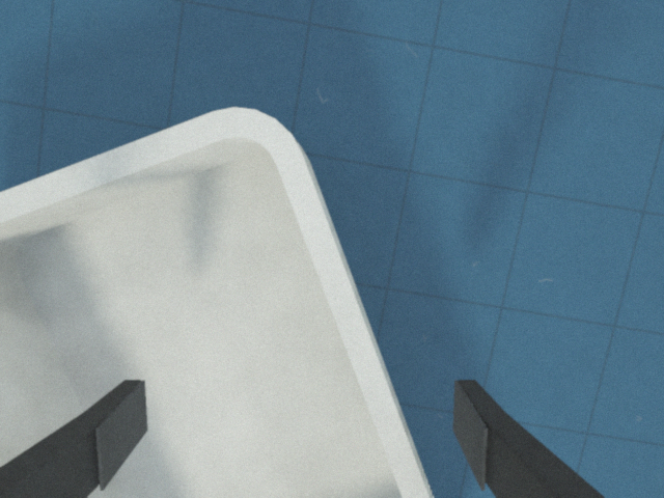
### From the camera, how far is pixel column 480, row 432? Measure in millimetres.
120 mm

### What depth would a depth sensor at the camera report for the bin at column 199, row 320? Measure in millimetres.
190 mm

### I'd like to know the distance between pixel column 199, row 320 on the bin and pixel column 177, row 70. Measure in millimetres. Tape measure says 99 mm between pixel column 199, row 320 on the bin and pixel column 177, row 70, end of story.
99 mm

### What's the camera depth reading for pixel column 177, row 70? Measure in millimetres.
192 mm

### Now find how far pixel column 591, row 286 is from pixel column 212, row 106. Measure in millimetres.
171 mm

